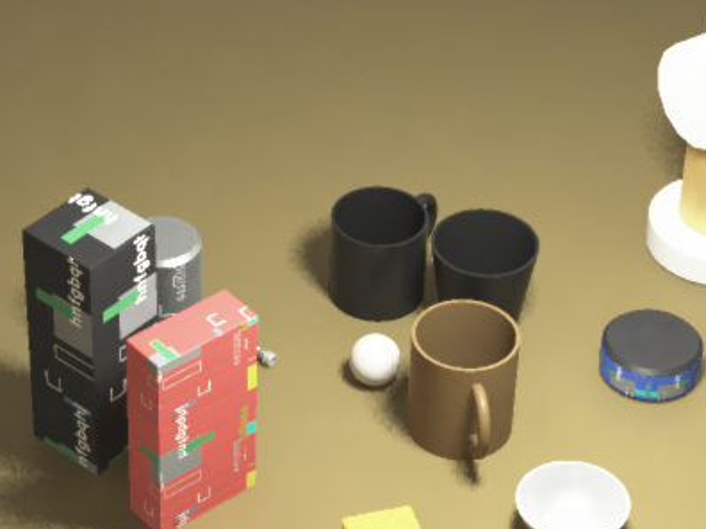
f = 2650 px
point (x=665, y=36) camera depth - 2.62 m
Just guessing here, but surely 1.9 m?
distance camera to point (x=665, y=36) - 2.62 m
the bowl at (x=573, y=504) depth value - 2.1 m
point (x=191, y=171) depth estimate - 2.43 m
